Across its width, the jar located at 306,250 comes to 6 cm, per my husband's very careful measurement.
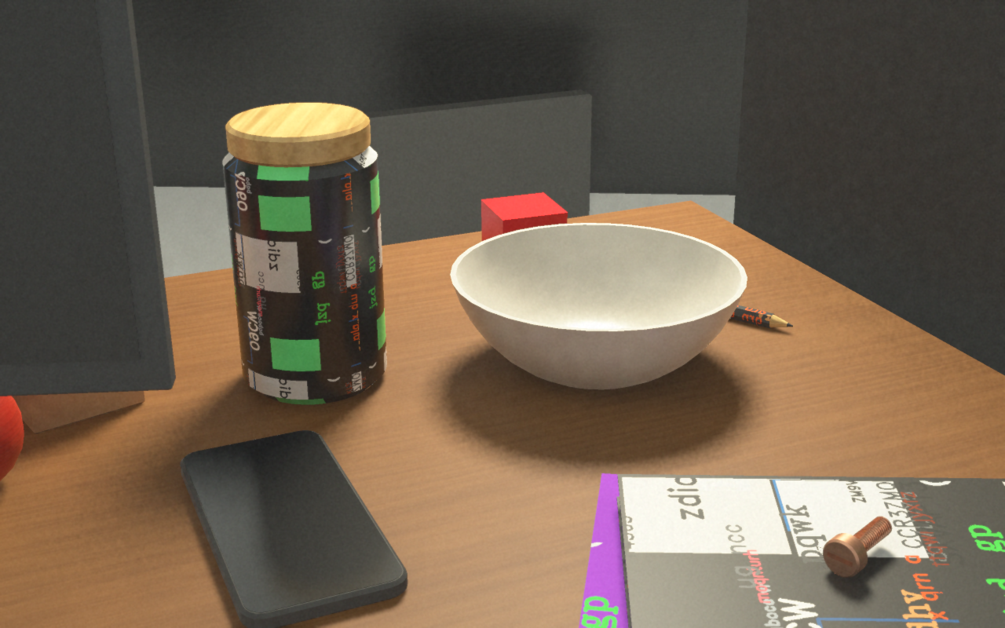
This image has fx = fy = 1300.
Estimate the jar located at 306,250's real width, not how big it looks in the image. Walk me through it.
Real size = 6.0 cm (given)
There's nothing to calculate: the width is 6.0 cm.
